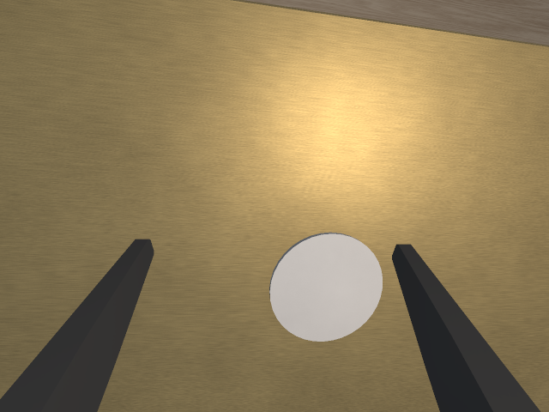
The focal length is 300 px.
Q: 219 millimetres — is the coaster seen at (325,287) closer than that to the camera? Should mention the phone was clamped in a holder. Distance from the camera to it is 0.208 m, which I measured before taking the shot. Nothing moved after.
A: yep
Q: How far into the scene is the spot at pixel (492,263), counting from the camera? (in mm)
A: roughly 227 millimetres
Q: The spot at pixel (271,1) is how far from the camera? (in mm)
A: roughly 805 millimetres
